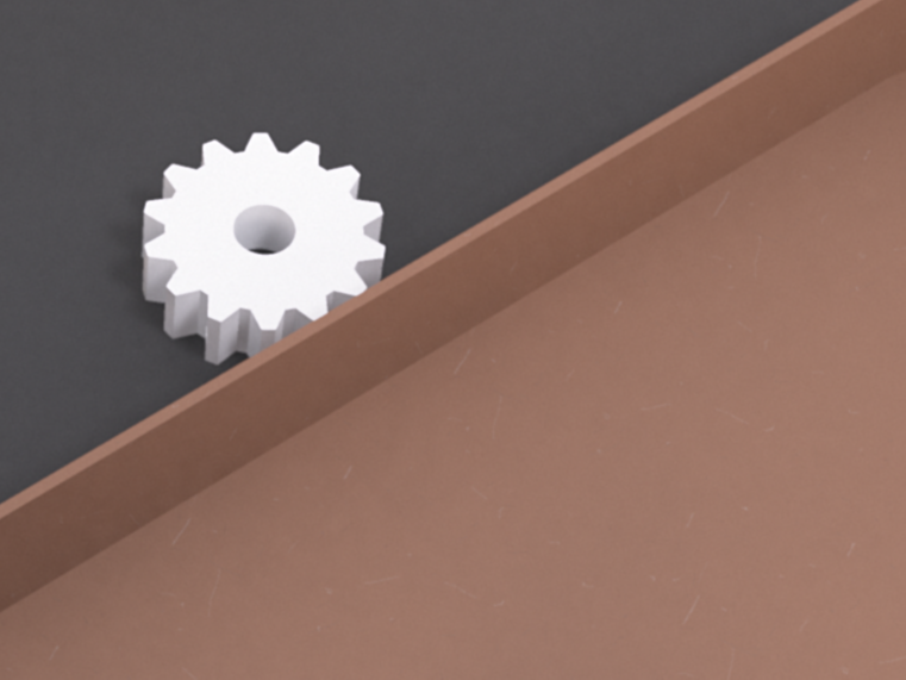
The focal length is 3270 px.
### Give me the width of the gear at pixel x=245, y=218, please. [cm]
4.2

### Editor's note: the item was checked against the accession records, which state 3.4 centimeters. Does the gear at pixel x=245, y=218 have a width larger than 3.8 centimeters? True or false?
false

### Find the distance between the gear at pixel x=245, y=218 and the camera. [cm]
44.7

